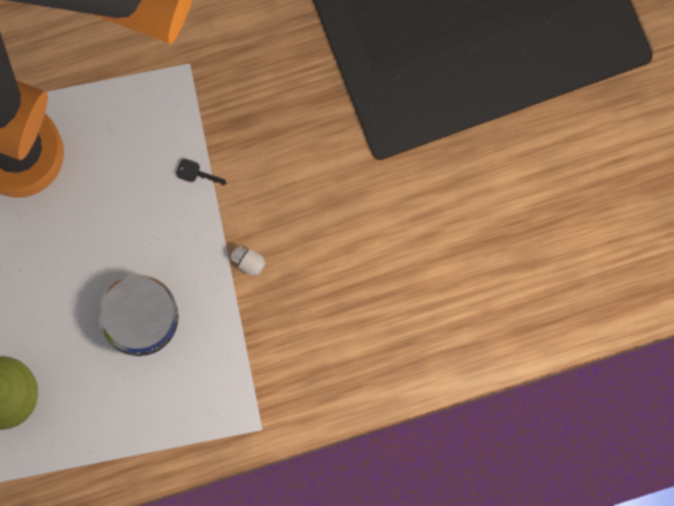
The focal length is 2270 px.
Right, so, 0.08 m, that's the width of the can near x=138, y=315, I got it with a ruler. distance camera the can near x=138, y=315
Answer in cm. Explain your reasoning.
True size = 8.0 cm, as given
Opposite edges: (99, 315), (178, 315)
Size in the image = 178 − 99 = 79 px
Distance from the camera = focal length × true size / size in the image = 2270 × 8.0 / 79 = 229.9 cm
